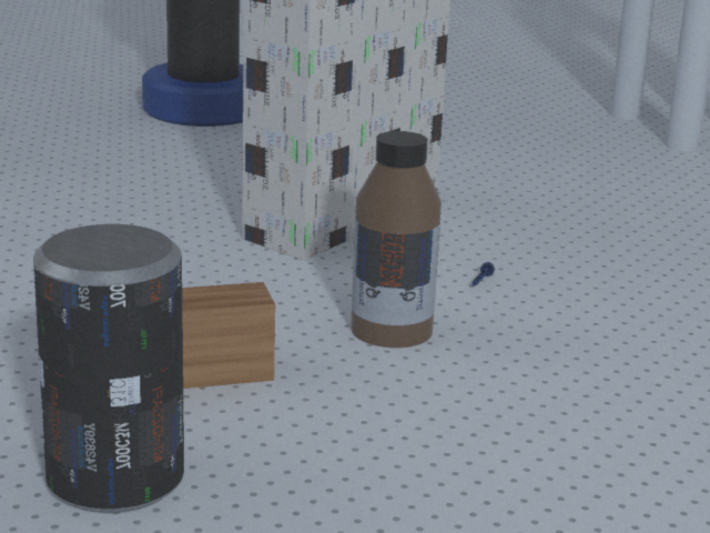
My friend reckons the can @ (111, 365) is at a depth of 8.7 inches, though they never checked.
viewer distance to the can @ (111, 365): 23.1 inches.
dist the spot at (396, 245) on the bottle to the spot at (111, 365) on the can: 9.1 inches.
